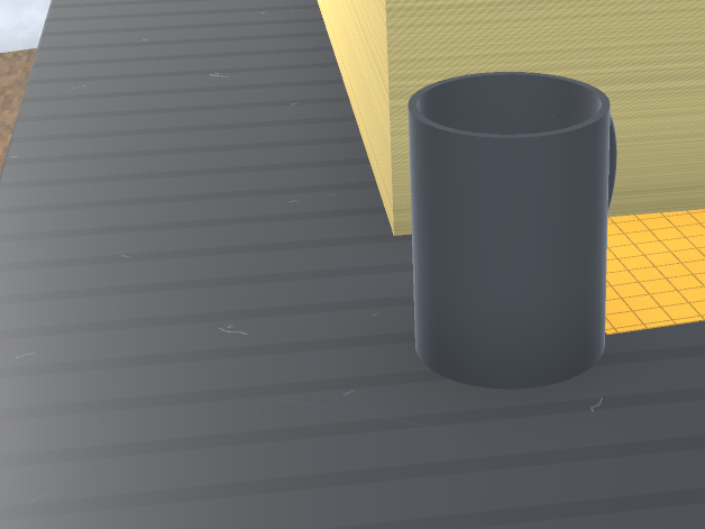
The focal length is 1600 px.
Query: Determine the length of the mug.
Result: 114 mm
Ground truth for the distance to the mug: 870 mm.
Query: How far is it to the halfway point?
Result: 435 mm
